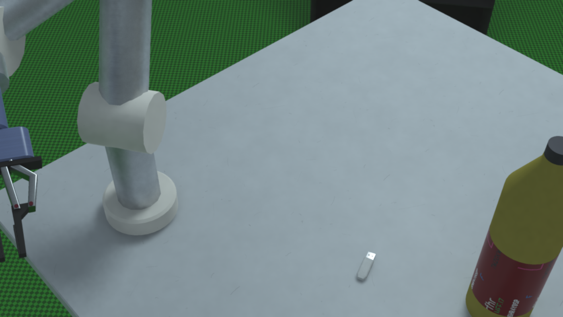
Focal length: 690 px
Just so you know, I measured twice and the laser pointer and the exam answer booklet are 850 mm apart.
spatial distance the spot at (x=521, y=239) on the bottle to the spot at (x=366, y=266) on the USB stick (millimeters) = 261
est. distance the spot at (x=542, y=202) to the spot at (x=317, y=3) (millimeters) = 2365
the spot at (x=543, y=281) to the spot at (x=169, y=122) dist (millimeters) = 681
